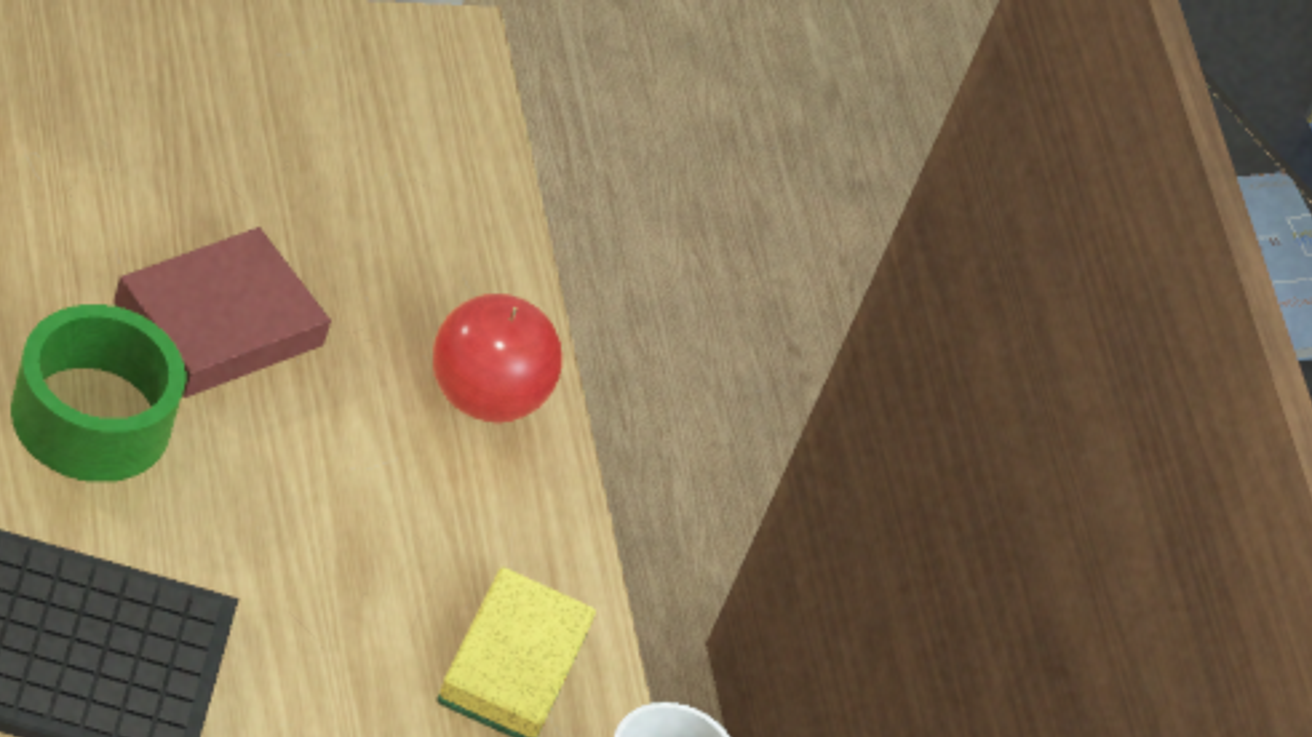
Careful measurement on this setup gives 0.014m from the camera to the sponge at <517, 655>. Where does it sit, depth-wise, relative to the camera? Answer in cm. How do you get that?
0.014m can't be right, so I'll go by the picture.
Physical span: about 6.2 cm
Opposite edges: (469, 633), (566, 679)
Span in the image = sqrt((566 - 469)^2 + (679 - 633)^2) = 107 px
Focal length: about 4440 px
Depth = focal length * physical span / span in the image = 4440 * 6.2 / 107 = 257.3 cm
